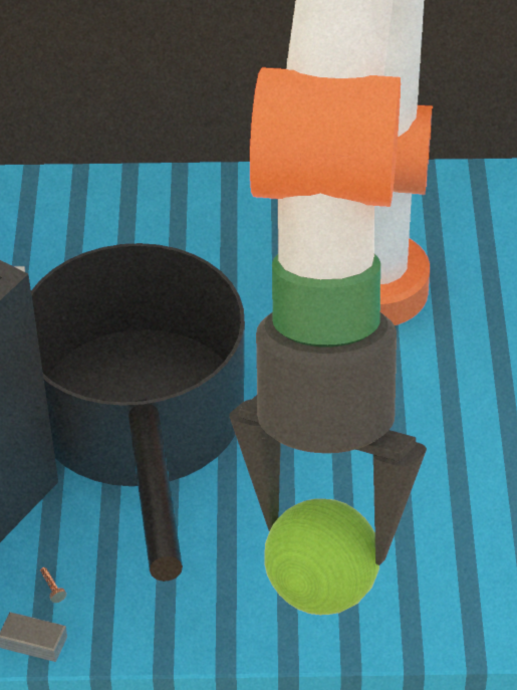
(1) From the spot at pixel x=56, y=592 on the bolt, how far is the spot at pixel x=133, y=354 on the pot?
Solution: 246 millimetres
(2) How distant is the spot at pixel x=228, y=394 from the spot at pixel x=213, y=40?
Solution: 548 millimetres
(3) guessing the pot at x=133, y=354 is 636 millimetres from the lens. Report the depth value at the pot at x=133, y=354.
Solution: 1535 millimetres
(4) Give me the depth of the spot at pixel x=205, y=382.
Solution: 1389 millimetres
